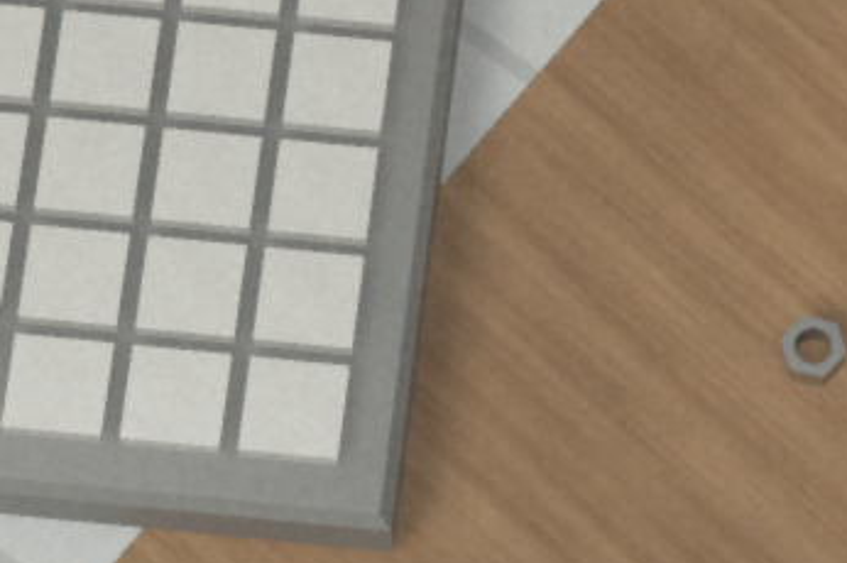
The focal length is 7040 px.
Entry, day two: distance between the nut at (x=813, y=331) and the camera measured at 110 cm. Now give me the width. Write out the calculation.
Distance = 110.0 cm (from the question)
Endpoints: (782, 351), (845, 351)
Apparent size = 845 − 782 = 63 px
Physical size = distance × apparent size ÷ focal length = 110.0 × 63 ÷ 7040 = 1.0 cm
